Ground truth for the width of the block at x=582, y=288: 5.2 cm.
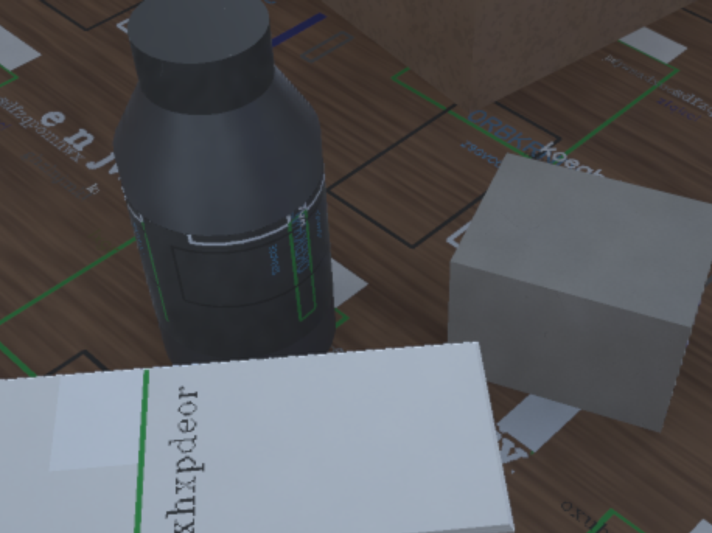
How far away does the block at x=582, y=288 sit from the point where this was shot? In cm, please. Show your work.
True span = 5.2 cm (your figure)
Edges: (457, 250), (694, 320)
Apparent span = √((694 − 457)² + (320 − 250)²) = 247 px
Focal length ≈ 1110 px
Distance from the camera = focal length × true span ÷ apparent span = 1110 × 5.2 ÷ 247 = 23.4 cm
